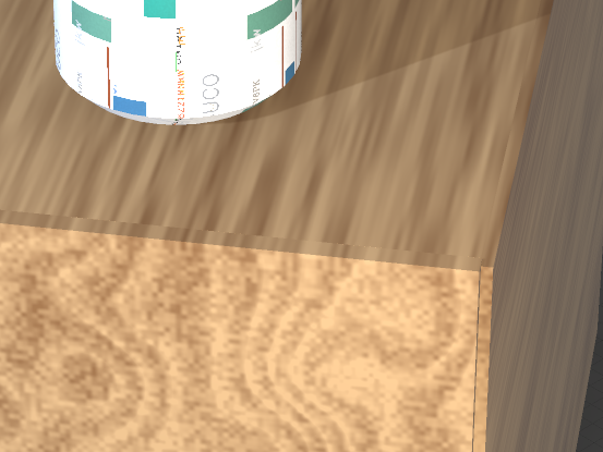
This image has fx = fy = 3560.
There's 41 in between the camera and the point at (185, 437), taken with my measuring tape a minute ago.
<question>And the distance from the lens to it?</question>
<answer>The depth is 41 in.</answer>
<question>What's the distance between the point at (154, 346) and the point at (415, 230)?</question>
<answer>It comes to 3.3 in.</answer>
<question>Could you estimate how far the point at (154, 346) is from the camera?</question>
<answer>40.4 in.</answer>
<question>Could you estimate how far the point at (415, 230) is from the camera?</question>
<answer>The depth is 39.8 in.</answer>
